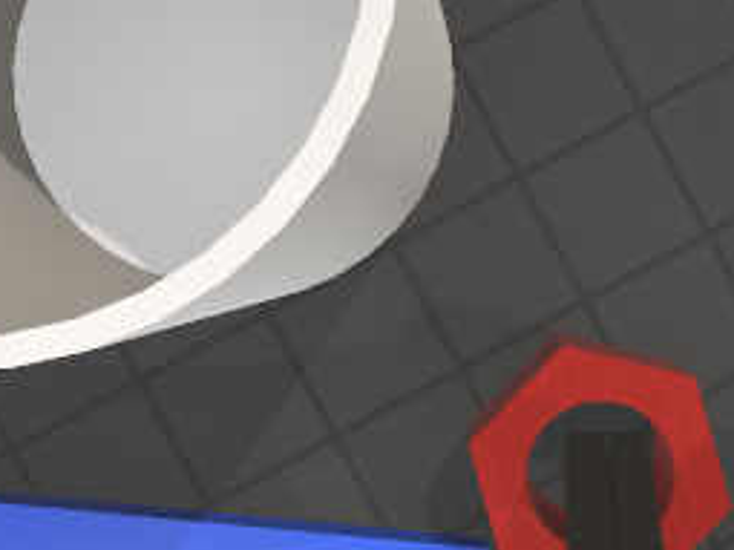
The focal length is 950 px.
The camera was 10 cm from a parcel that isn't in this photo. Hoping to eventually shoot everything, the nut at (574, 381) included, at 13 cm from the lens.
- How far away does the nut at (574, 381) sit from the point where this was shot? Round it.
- 15 cm
